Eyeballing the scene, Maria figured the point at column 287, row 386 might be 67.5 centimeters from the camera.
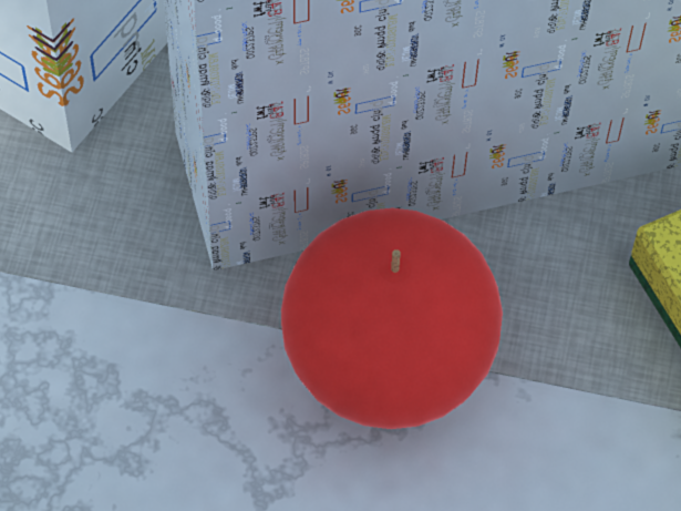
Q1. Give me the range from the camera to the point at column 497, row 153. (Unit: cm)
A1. 75.9 centimeters.

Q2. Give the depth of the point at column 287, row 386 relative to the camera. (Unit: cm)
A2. 75.8 centimeters.

